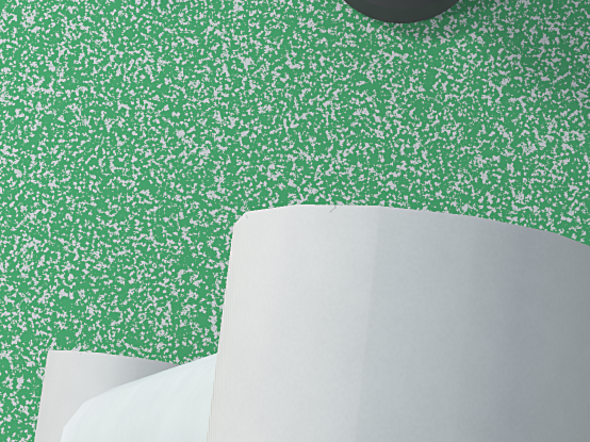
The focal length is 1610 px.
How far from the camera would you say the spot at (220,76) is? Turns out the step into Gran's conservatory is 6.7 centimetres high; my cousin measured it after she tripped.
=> 92.5 centimetres
